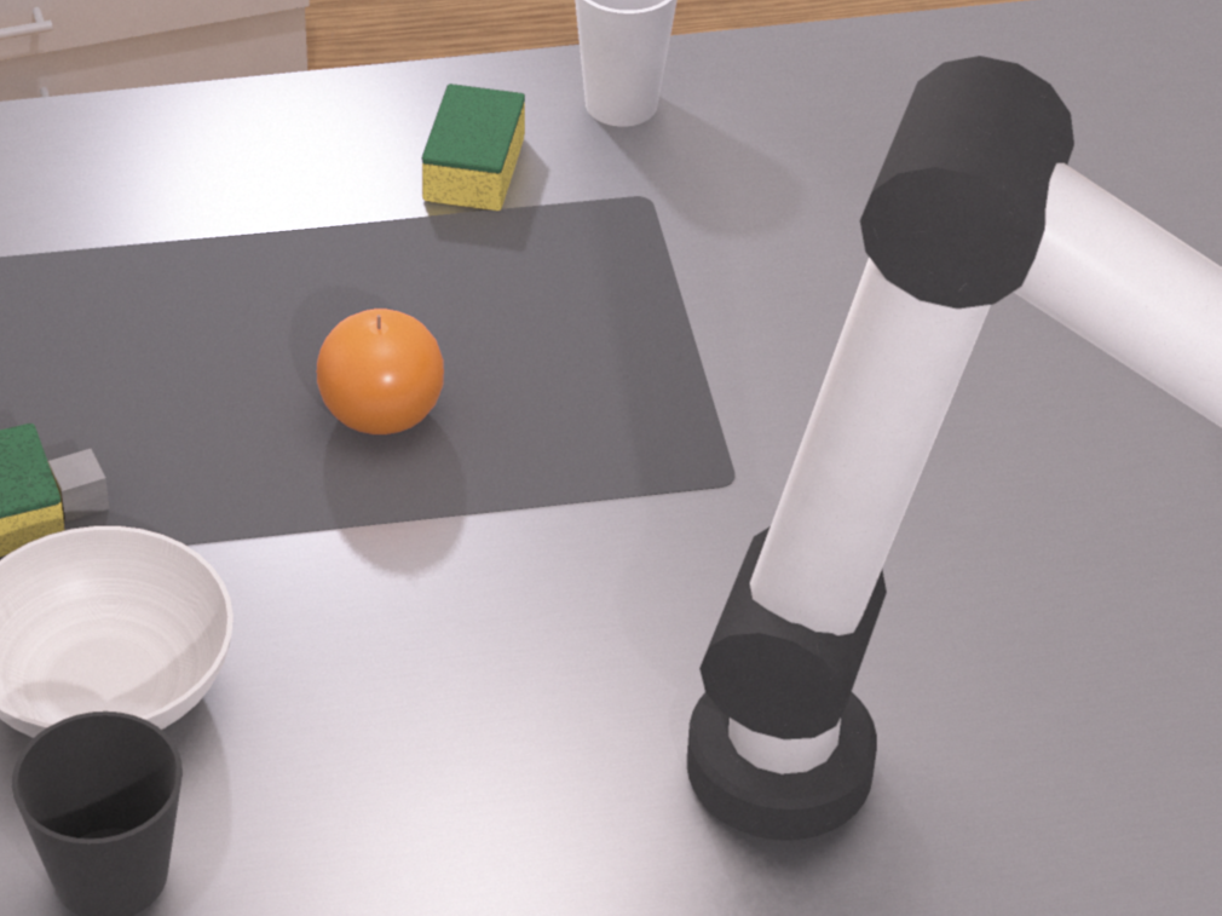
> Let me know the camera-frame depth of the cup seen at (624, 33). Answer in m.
Approx. 2.07 m
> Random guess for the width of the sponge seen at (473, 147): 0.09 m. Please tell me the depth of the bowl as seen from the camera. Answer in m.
Approx. 1.77 m
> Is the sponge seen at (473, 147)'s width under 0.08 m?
Yep
